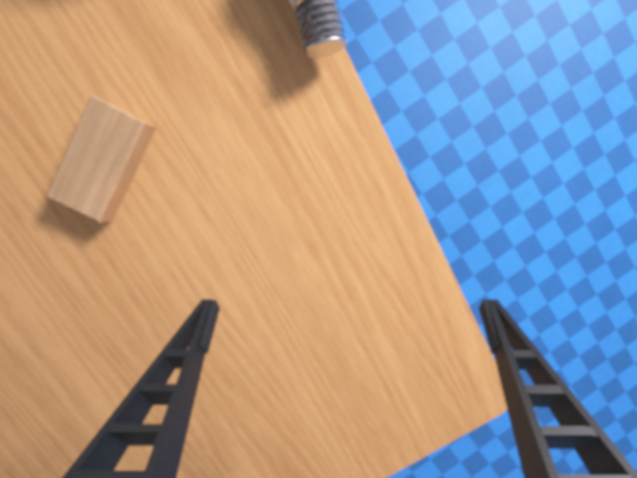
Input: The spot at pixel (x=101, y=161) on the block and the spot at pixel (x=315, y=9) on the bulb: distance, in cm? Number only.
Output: 14.9
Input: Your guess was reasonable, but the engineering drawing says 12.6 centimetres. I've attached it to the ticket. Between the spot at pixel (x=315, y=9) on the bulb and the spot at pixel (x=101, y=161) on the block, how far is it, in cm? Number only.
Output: 12.6
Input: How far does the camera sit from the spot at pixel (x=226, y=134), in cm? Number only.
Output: 20.9
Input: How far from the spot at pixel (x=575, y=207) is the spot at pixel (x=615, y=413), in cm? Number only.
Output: 15.2
